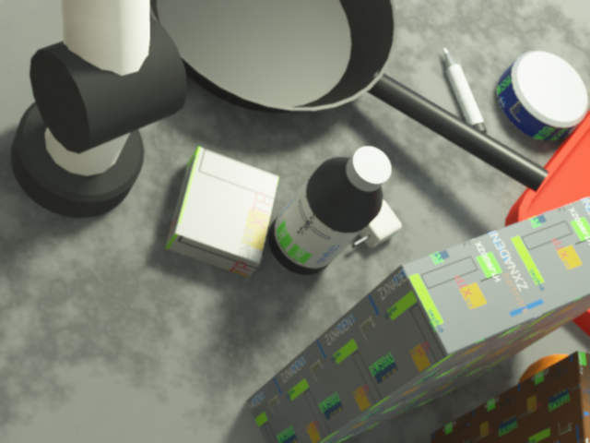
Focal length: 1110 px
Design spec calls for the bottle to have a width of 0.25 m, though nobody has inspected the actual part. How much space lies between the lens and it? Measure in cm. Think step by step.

Physical size ≈ 5.6 cm
Edge pixels: (305, 182), (358, 234)
Size in pixels = √((358 - 305)² + (234 - 182)²) = 74 px
Distance from the camera = focal length × physical size / size in pixels = 1110 × 5.6 / 74 = 84.0 cm
